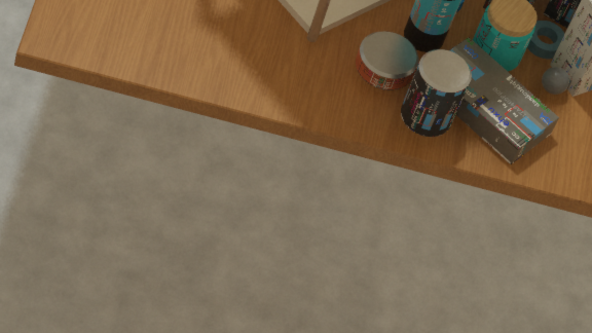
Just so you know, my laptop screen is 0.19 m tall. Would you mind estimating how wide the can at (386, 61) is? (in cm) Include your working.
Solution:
Depth ≈ 272.6 cm
Edges: (359, 50), (414, 71)
Size in pixels = √((414 − 359)² + (71 − 50)²) = 59 px
Focal length ≈ 1950 px
Physical size = depth × size in pixels ÷ focal length = 272.6 × 59 ÷ 1950 = 8.2 cm
